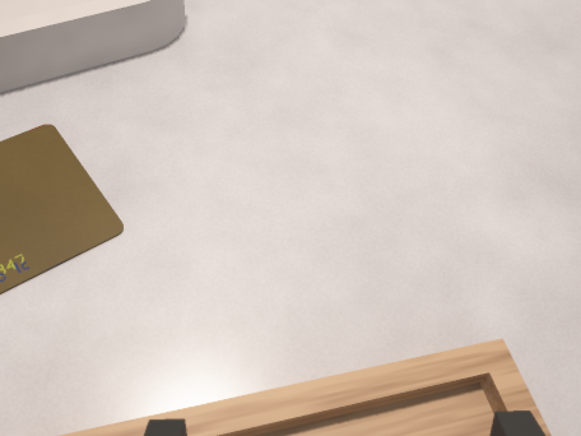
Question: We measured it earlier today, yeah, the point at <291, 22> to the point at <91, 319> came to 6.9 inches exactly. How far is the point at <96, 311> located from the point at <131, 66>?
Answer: 4.7 inches

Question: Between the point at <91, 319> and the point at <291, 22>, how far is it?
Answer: 6.9 inches

